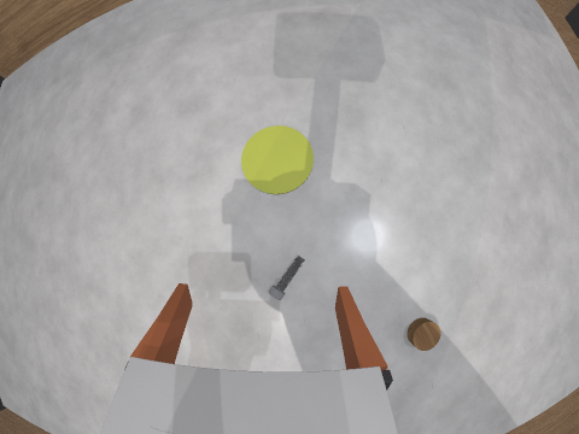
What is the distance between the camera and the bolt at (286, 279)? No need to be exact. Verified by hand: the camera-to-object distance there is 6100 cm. 6100 cm can't be right. It looks like about 32 cm.
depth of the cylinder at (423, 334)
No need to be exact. 29 cm.
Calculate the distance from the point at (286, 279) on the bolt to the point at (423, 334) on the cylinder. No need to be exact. 18 cm.
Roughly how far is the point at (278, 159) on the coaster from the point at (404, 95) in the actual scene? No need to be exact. 21 cm.
